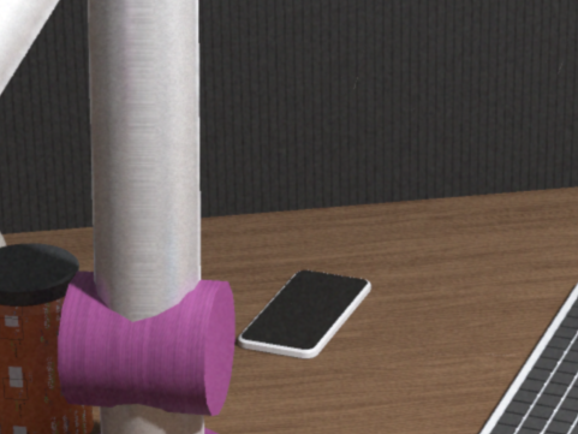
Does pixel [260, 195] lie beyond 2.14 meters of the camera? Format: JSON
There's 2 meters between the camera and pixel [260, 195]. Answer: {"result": false}
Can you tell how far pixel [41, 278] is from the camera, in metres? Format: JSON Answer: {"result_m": 1.5}
